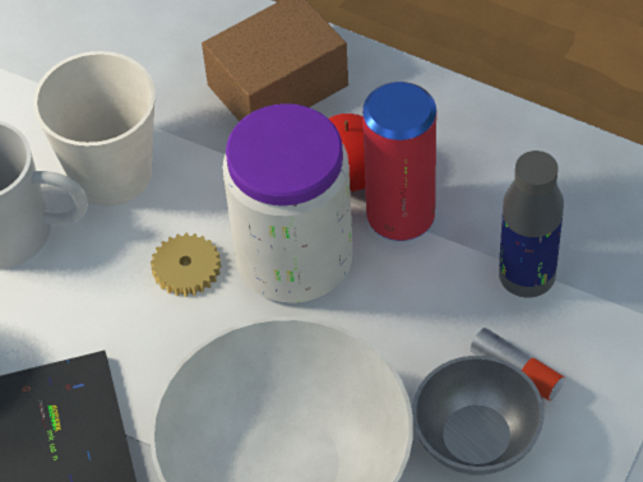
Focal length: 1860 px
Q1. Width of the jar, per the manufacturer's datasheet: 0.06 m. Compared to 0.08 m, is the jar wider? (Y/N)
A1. N

